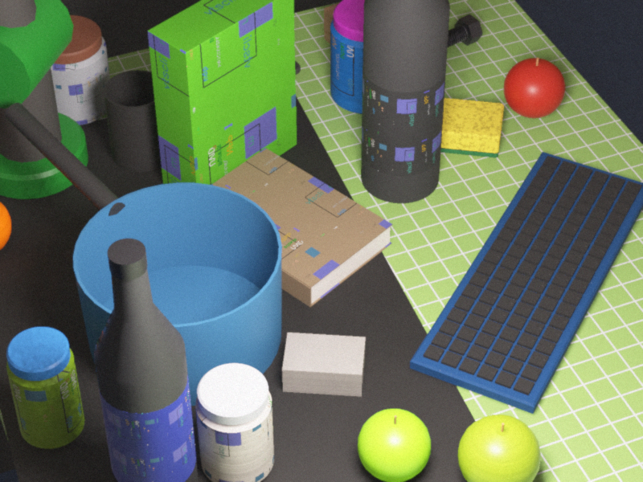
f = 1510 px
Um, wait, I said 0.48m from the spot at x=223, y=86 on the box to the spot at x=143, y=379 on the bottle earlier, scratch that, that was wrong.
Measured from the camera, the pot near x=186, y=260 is 1.59m away.
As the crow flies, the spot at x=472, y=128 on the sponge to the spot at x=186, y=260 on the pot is 0.37m.
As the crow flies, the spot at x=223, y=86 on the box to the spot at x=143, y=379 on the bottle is 0.45m.
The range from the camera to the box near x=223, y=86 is 1.59m.
